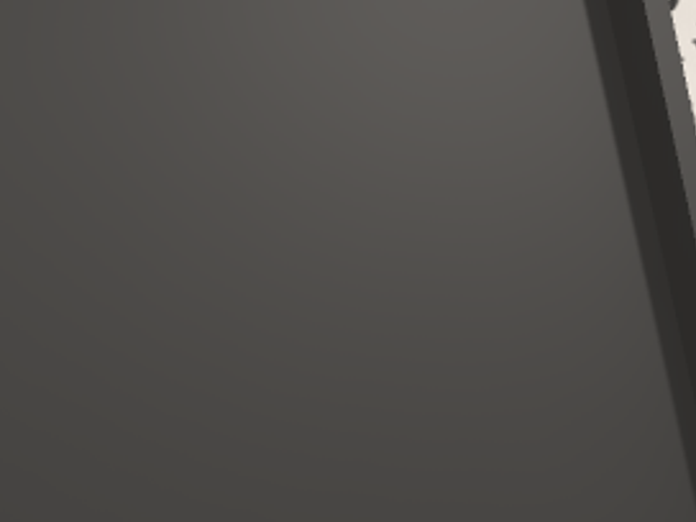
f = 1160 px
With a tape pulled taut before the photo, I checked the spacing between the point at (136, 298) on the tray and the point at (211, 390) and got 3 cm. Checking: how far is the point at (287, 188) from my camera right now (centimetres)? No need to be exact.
29 cm.
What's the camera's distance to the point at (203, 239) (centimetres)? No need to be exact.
29 cm.
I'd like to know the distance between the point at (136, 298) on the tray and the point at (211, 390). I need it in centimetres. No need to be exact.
3 cm.
